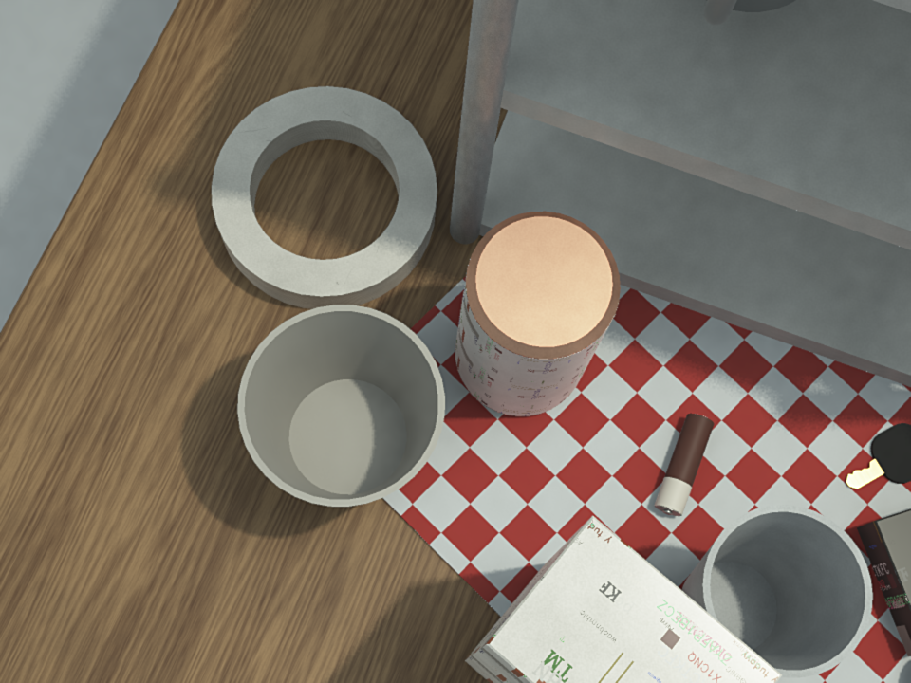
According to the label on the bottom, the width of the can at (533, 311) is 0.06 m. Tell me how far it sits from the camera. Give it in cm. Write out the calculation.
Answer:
Actual span ≈ 6.0 cm (given)
Edges: (465, 277), (596, 347)
Span in the image = √((596 − 465)² + (347 − 277)²) = 149 px
Focal length ≈ 1340 px
Distance from the camera = focal length × actual span ÷ span in the image = 1340 × 6.0 ÷ 149 = 54.0 cm
